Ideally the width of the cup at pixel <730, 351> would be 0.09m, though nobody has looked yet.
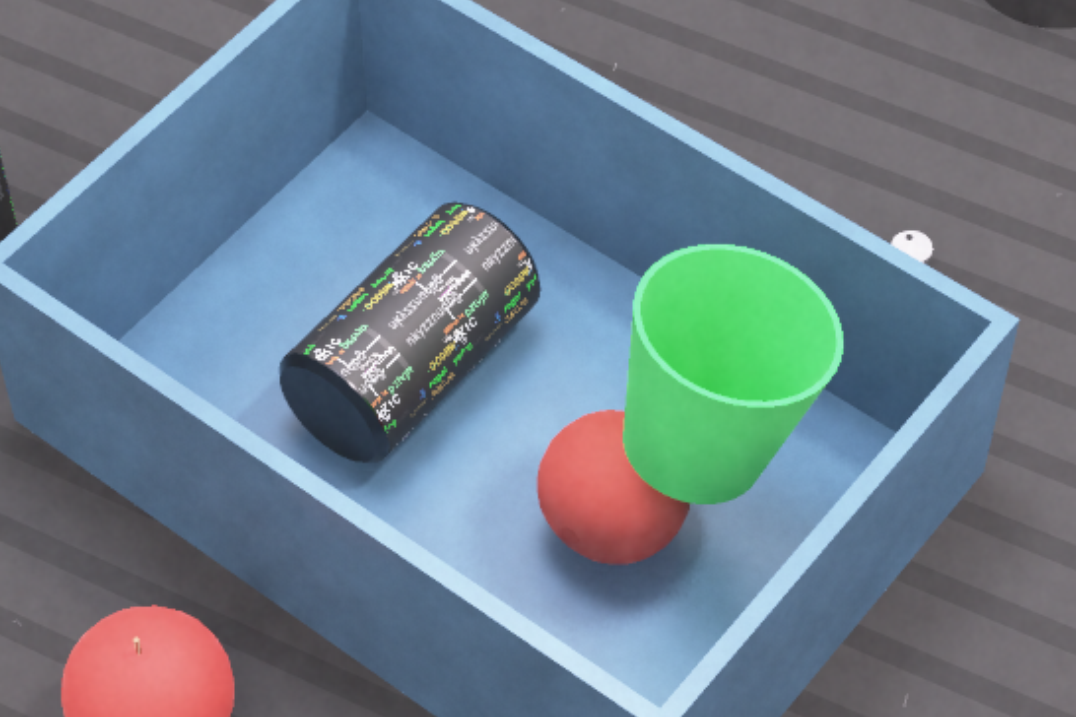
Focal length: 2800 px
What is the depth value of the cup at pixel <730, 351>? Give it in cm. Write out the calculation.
Actual span ≈ 8.4 cm
Edges: (632, 311), (793, 428)
Span in the image = √((793 - 632)² + (428 - 311)²) = 199 px
Distance = focal length × actual span / span in the image = 2800 × 8.4 / 199 = 118.2 cm
